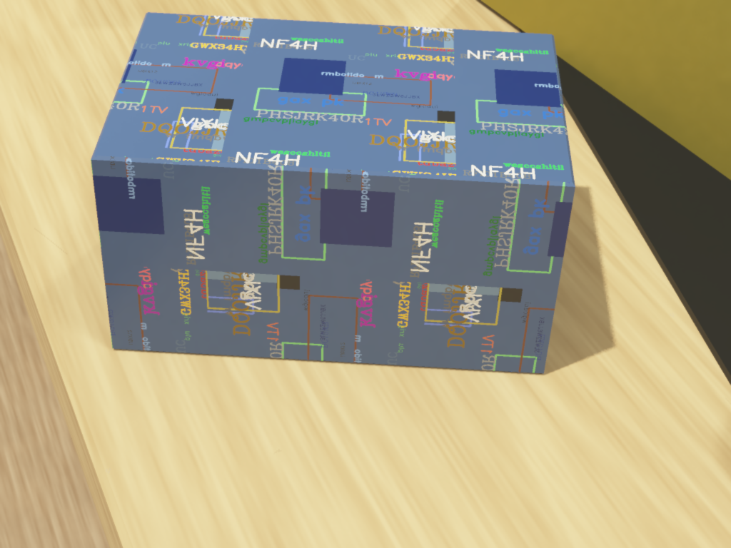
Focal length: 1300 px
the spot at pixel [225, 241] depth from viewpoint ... 13.3 inches.
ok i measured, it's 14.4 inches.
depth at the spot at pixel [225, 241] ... 14.4 inches.
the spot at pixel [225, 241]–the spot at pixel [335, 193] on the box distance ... 1.4 inches.
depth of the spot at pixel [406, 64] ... 15.6 inches.
